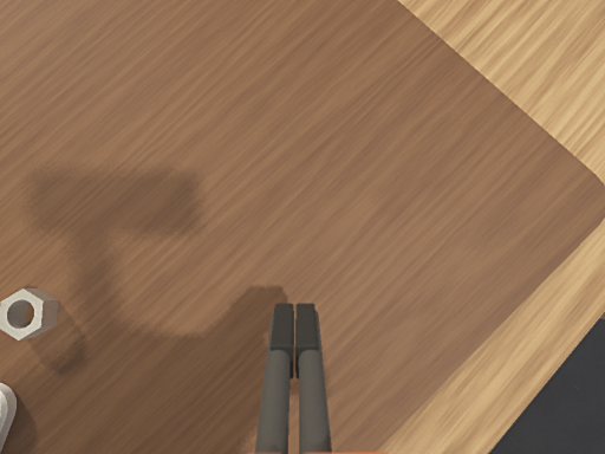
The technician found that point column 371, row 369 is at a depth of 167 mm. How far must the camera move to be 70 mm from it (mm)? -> 97 mm
